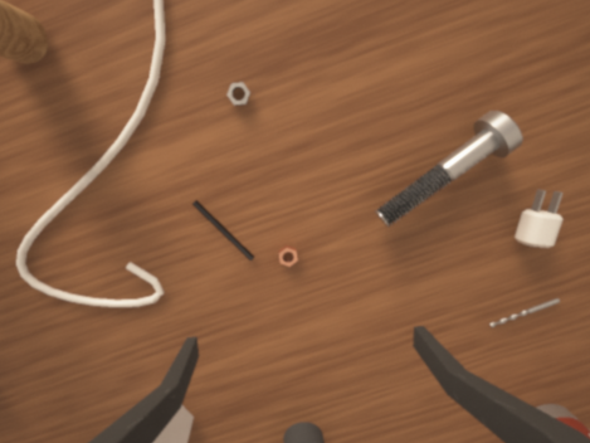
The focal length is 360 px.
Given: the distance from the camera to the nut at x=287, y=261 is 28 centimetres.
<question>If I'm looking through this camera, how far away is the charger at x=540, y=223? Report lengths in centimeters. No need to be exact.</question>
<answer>The camera is 27 centimetres from the charger at x=540, y=223.</answer>
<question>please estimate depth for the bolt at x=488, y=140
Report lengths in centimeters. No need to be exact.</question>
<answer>Depth: 25 centimetres.</answer>
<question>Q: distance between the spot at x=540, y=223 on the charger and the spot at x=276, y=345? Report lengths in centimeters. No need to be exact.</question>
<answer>I get 23 centimetres.</answer>
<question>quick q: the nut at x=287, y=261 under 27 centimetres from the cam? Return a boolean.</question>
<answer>False</answer>
